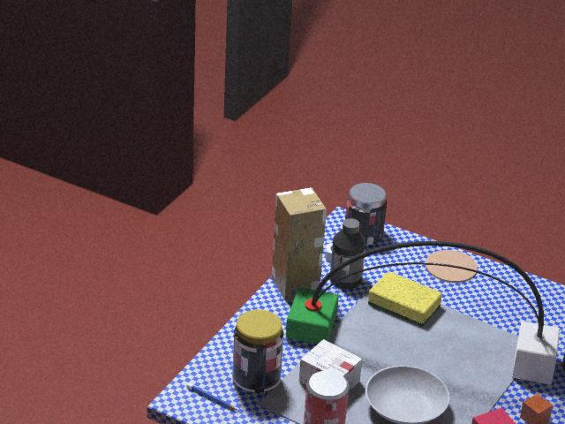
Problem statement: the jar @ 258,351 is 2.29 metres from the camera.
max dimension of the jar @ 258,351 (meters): 0.14
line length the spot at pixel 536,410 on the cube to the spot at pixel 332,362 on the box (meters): 0.34
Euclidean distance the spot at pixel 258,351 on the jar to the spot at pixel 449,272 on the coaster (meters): 0.51
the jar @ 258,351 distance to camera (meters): 2.29
